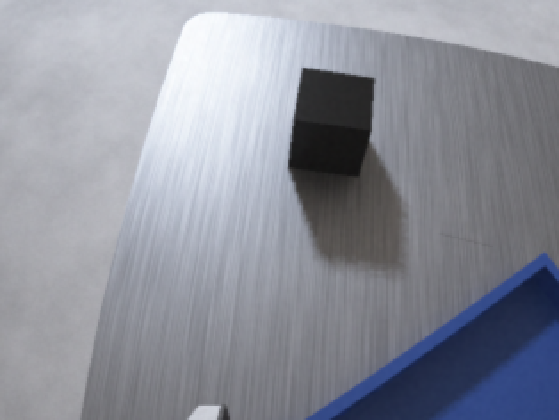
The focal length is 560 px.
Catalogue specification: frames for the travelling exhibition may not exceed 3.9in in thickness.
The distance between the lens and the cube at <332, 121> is 9in.
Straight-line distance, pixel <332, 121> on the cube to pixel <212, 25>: 4.8in.
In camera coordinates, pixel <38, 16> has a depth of 12.4in.
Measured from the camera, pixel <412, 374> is 7.9in away.
